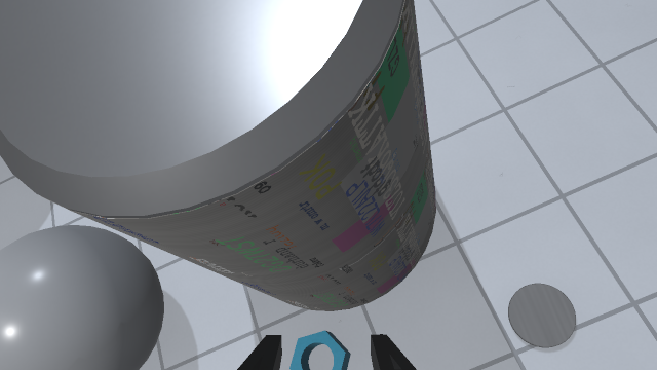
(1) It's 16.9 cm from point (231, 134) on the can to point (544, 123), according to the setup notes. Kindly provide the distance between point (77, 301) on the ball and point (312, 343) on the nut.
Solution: Around 8.5 cm
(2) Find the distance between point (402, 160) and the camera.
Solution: Around 10.9 cm
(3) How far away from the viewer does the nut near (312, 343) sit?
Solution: Around 18 cm
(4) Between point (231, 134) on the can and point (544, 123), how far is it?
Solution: 16.9 cm
